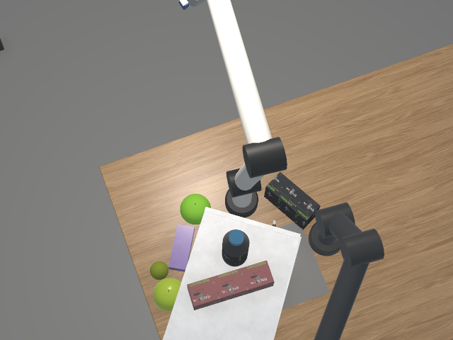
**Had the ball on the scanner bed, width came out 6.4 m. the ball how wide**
It looks closer to 0.04 m, so I'd double-check that 6.4 m.

